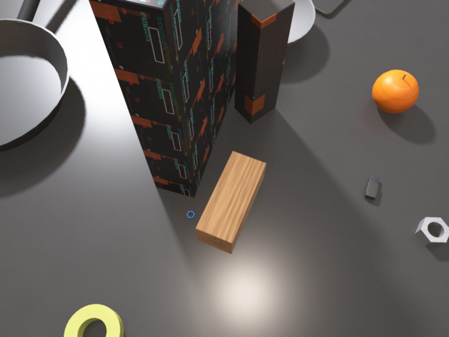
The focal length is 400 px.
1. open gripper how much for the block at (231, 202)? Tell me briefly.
Somewhere near 0.049 meters.
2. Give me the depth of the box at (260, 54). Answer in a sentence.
That's 0.466 meters.
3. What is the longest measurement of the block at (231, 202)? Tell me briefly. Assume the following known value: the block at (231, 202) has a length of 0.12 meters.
From what you told me, 0.12 meters.
